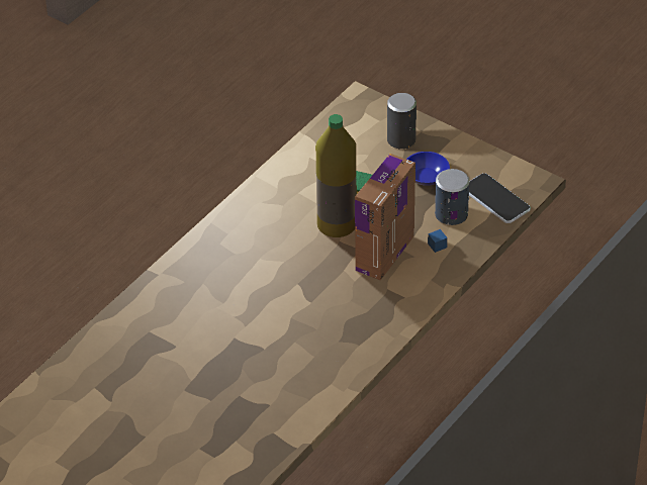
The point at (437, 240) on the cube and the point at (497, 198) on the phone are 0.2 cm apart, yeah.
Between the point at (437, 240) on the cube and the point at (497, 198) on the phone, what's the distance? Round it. Roughly 0.2 m. The 0.2 cm figure must have the wrong number or unit.
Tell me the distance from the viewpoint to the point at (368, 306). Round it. 4.9 m
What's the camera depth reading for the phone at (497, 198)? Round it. 5.1 m
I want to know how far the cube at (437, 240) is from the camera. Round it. 5 m
